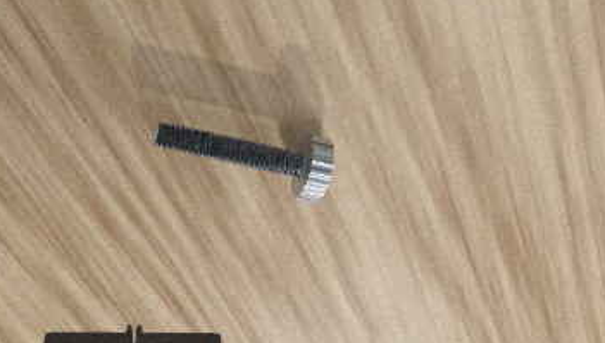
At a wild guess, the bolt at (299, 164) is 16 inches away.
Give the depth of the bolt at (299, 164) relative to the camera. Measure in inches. 6
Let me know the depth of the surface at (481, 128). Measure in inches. 7
